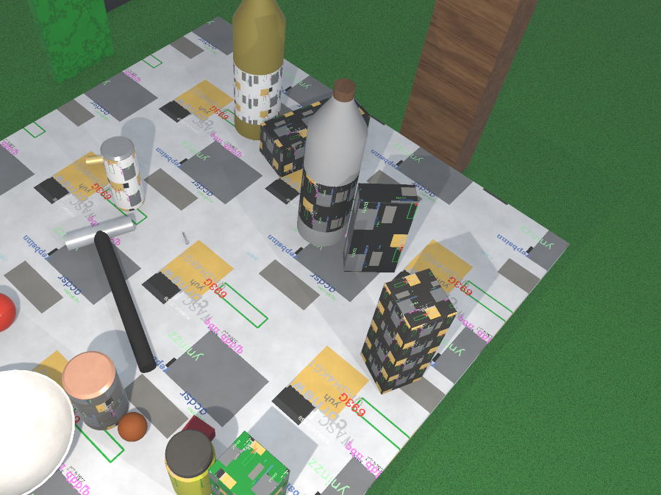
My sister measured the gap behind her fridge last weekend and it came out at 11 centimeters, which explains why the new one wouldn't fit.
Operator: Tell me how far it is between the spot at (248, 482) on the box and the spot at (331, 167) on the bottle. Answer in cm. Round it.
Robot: 45 centimeters
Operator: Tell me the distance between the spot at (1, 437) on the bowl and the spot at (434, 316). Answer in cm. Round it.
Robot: 60 centimeters
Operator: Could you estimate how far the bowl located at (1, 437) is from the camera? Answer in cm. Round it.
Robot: 84 centimeters
